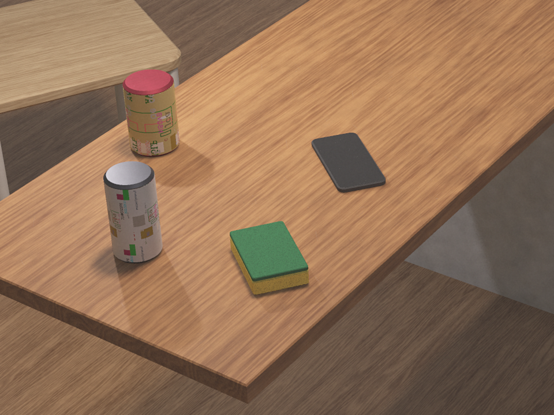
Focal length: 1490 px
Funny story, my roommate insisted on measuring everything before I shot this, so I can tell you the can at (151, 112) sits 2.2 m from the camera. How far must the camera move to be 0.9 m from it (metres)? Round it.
That would be 1.3 m.
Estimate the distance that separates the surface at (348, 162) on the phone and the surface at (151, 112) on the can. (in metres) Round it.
I get 0.3 m.
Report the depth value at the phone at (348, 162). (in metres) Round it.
The camera is 2.2 m from the phone at (348, 162).
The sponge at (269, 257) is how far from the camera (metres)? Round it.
The depth is 2 m.
